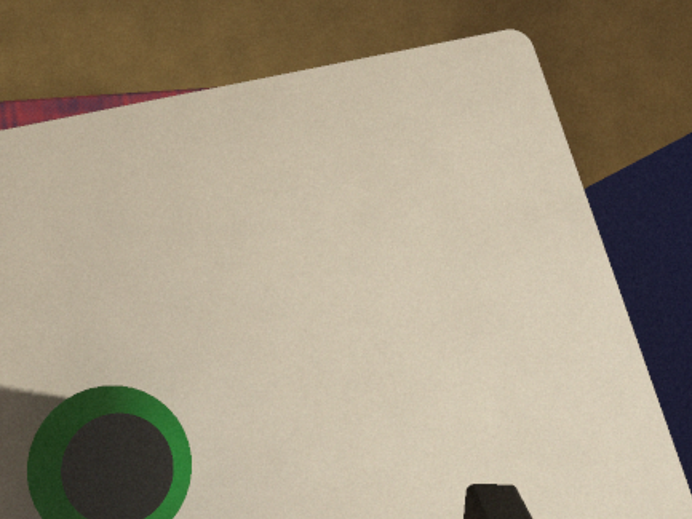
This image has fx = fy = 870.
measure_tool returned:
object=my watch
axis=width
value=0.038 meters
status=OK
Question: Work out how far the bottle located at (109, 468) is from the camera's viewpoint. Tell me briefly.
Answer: 0.226 meters from the camera.

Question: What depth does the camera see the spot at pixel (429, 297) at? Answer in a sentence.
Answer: The spot at pixel (429, 297) sits about 0.441 meters away.

